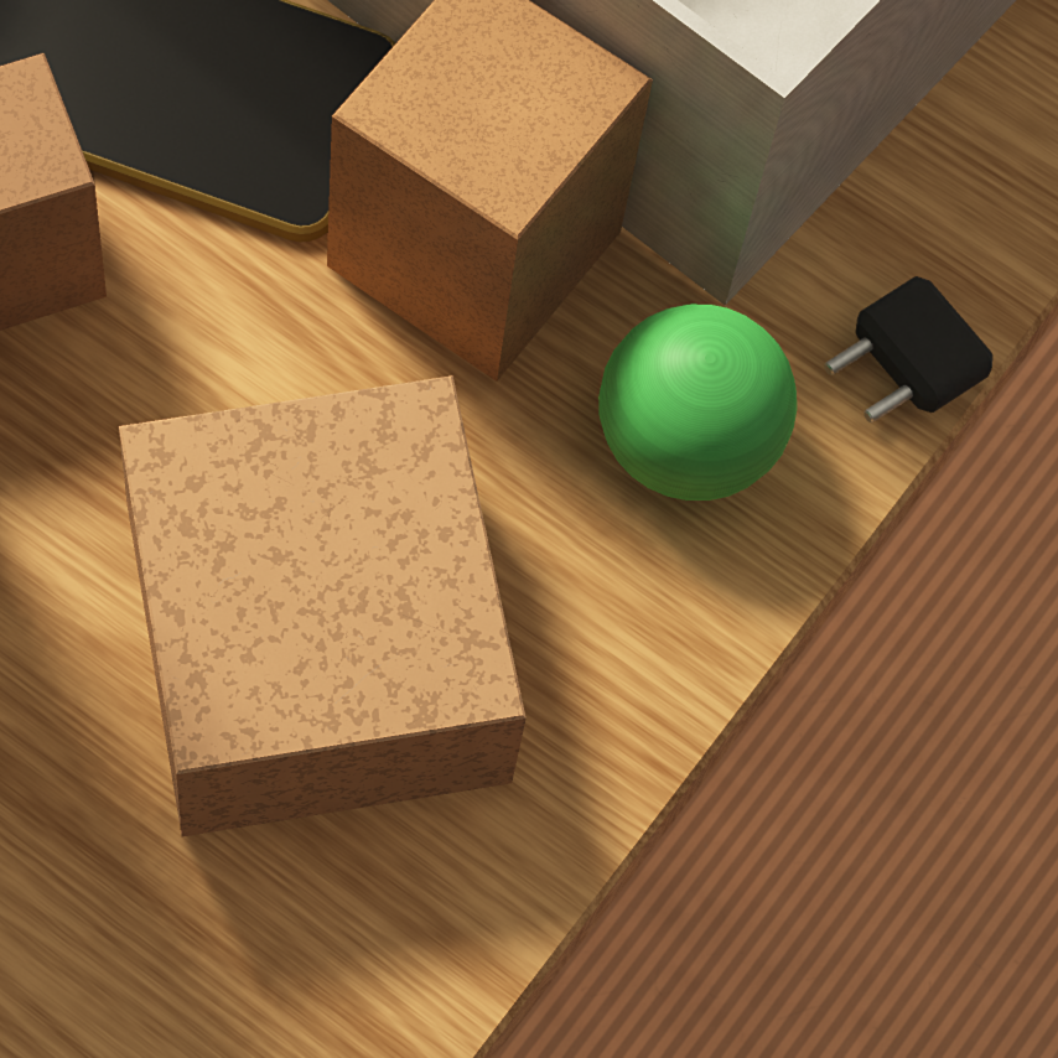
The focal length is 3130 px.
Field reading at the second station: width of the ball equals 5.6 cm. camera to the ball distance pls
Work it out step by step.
Real size = 5.6 cm (from the question)
Opposite edges: (598, 402), (795, 402)
Apparent size = 795 - 598 = 197 px
Depth = focal length * real size / apparent size = 3130 * 5.6 / 197 = 89.0 cm
